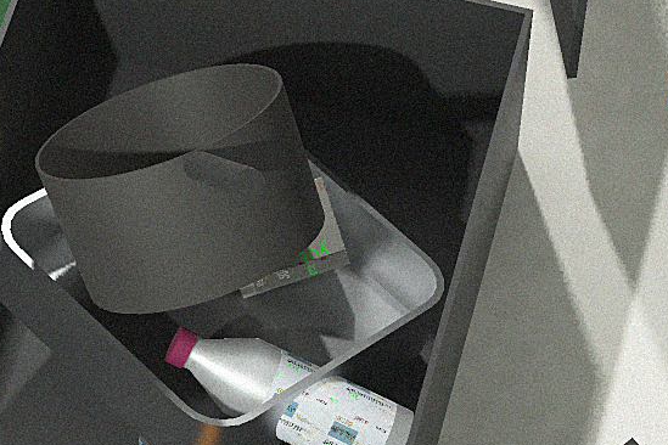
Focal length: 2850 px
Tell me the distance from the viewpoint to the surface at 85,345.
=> Around 7.2 feet
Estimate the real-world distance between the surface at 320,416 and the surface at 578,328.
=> Around 0.9 feet
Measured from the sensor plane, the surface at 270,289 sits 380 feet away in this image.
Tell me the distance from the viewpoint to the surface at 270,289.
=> It looks closer to 7.6 feet, so I'd double-check that 380 feet.
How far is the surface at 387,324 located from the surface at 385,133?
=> Around 0.7 feet
